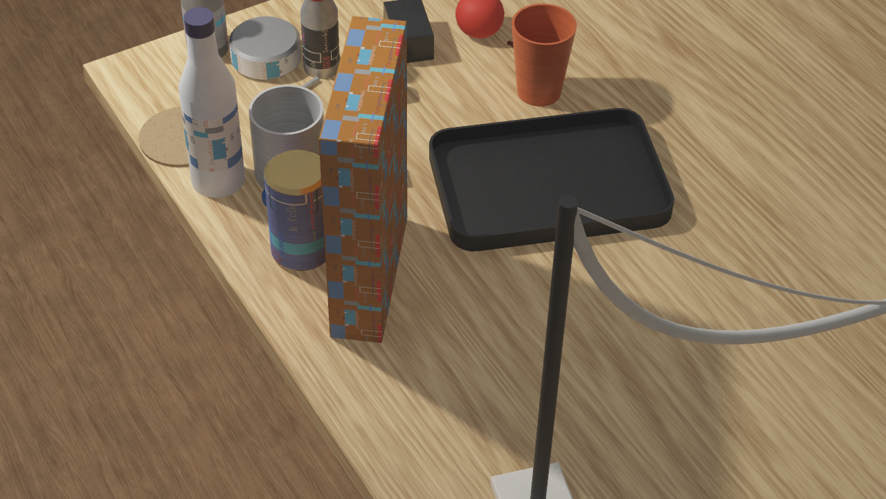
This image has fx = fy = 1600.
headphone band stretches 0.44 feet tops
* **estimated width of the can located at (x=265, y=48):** 0.3 feet
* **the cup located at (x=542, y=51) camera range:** 6 feet
